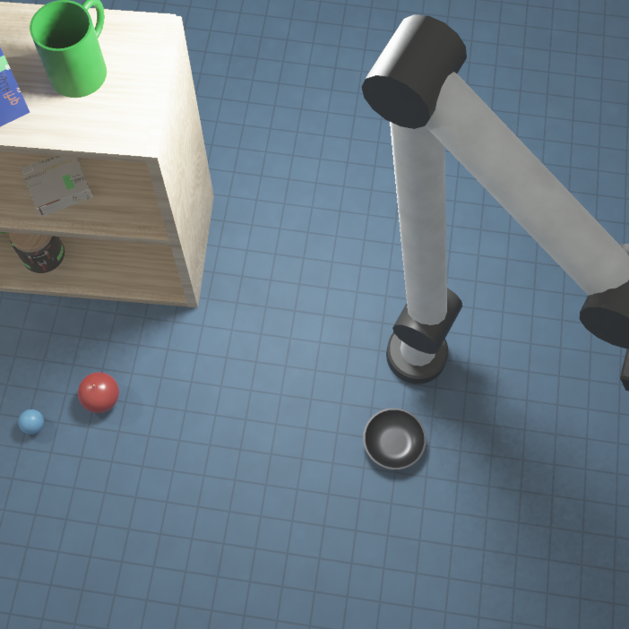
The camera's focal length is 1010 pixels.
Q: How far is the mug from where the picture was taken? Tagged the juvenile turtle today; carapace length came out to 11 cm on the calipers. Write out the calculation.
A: Physical span ≈ 7.6 cm
Opposite edges: (36, 49), (99, 47)
Span in the image = √((99 − 36)² + (49 − 47)²) = 63 px
Distance from the camera = focal length × physical span / span in the image = 1010 × 7.6 / 63 = 121.8 cm
